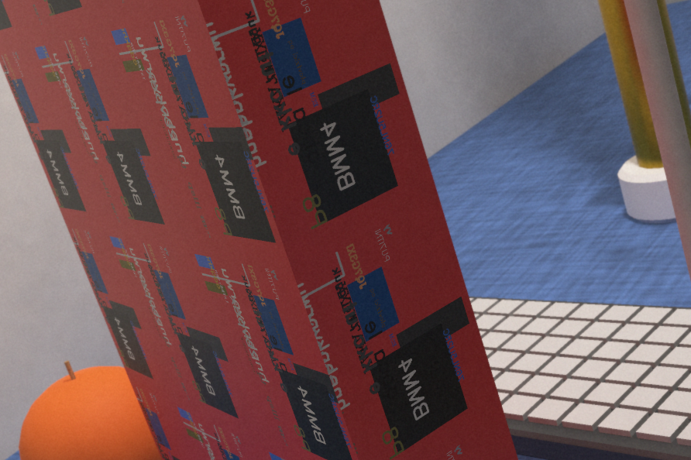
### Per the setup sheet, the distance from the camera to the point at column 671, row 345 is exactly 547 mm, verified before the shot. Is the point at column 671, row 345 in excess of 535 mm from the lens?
yep

